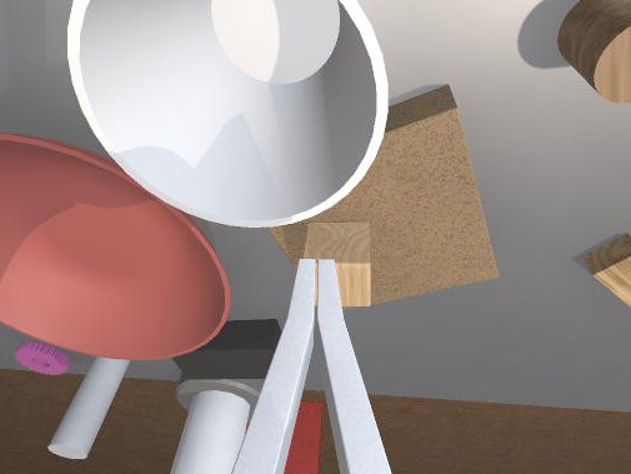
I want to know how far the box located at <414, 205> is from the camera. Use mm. 210 mm
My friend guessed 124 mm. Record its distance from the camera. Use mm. 210 mm
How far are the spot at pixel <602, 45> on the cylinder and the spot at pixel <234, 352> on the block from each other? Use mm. 281 mm
